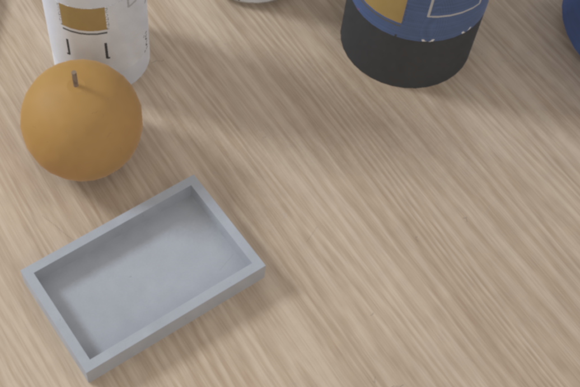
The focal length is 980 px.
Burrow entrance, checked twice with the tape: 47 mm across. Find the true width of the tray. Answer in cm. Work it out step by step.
Distance from the camera ≈ 48.9 cm
Edges: (112, 219), (178, 329)
Span in the image = √((178 − 112)² + (329 − 219)²) = 128 px
Real span = distance from the camera × span in the image / focal length = 48.9 × 128 / 980 = 6.4 cm
